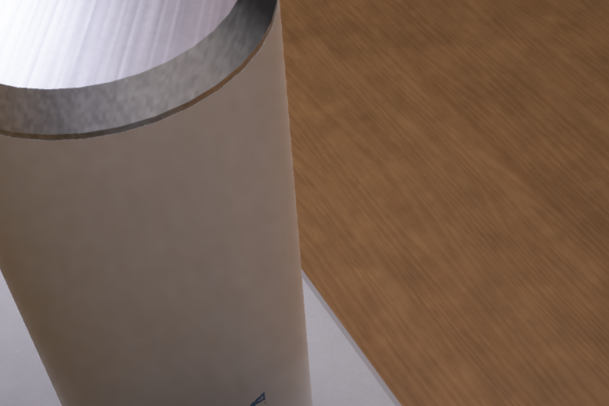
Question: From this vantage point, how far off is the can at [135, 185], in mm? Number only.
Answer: 131

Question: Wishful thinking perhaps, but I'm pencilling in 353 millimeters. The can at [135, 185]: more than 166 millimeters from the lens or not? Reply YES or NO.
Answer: NO

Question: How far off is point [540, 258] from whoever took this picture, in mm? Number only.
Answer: 1296

